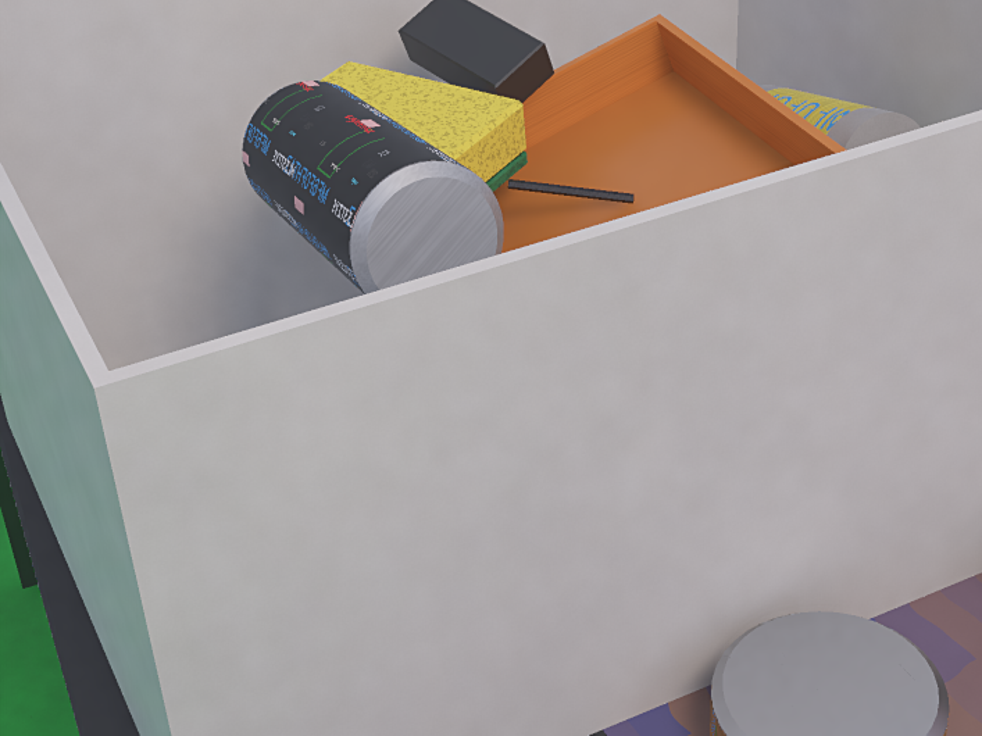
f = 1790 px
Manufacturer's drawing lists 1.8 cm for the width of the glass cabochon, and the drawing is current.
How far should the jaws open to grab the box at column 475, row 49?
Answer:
3.3 cm
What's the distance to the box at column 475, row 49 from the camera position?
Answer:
75.7 cm
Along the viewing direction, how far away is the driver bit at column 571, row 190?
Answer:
71.2 cm
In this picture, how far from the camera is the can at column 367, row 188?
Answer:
56.6 cm
